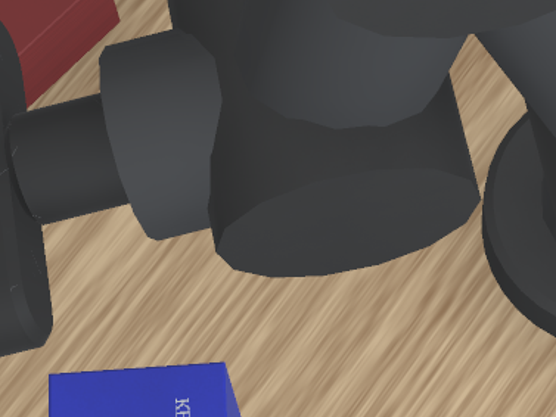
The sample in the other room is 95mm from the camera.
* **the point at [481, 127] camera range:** 888mm
